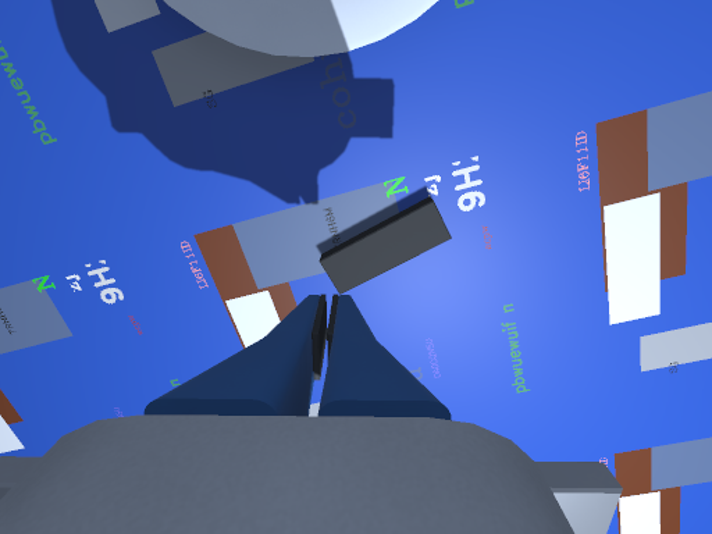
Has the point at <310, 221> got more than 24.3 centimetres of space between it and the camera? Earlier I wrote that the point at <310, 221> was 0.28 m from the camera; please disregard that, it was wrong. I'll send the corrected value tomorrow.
no
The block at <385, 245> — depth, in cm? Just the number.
19.8
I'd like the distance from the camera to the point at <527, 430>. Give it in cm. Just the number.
25.5
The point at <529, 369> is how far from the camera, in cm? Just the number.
23.8
